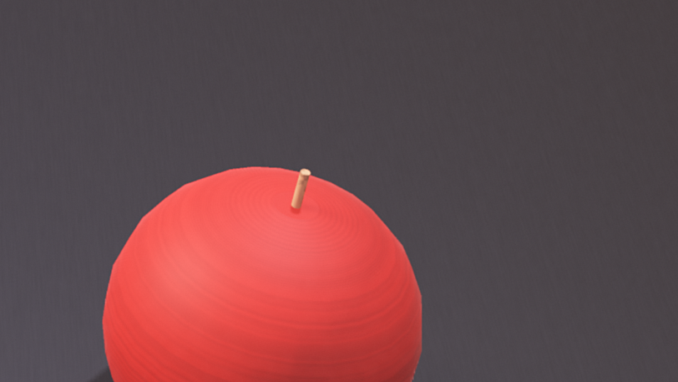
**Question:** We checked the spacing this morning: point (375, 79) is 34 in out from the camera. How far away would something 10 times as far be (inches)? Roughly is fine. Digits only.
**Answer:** 340

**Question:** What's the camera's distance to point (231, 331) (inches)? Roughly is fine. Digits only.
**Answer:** 25

